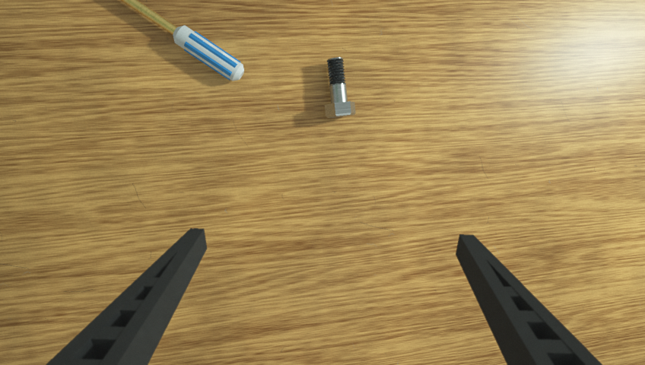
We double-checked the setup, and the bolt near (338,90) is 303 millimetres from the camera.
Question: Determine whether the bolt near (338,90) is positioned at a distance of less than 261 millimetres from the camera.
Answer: Nope

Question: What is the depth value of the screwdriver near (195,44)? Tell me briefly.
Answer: The depth is 286 millimetres.

